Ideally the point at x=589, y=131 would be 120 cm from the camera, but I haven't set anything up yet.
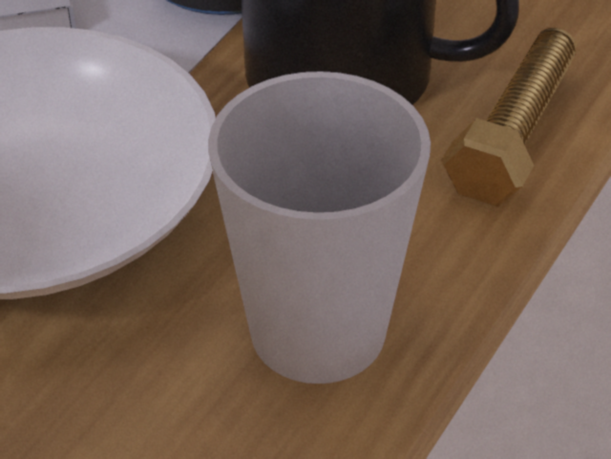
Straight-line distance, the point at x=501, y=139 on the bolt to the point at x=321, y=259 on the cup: 14 cm.
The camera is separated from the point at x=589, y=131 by 58 cm.
